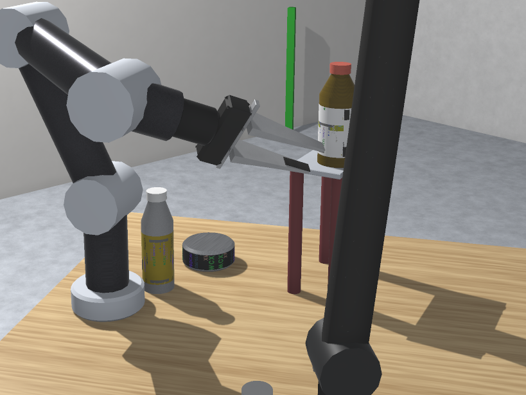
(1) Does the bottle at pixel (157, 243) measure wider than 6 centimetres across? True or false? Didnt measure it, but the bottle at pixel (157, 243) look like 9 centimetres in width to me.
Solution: False
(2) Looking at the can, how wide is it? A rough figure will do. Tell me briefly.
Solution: The can has a width of 8 centimetres.
